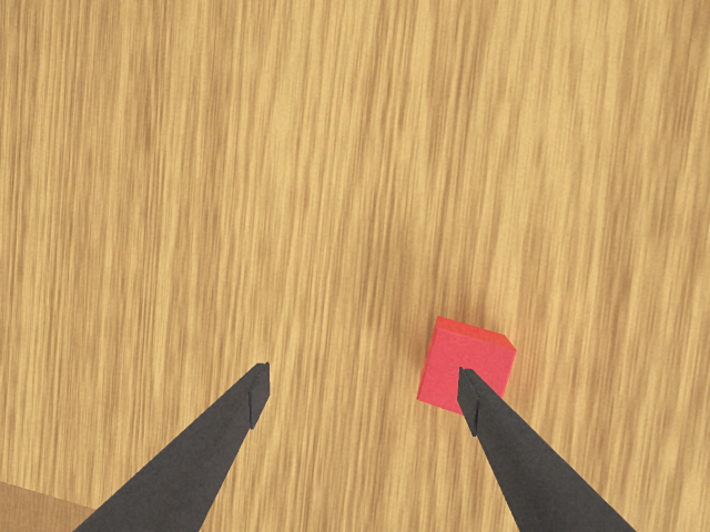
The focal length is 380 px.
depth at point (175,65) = 10.7 inches
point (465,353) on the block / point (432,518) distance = 4.9 inches
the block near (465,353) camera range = 7.6 inches
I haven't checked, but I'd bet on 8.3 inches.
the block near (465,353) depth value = 7.6 inches
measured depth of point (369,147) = 9.5 inches
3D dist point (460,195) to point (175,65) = 8.6 inches
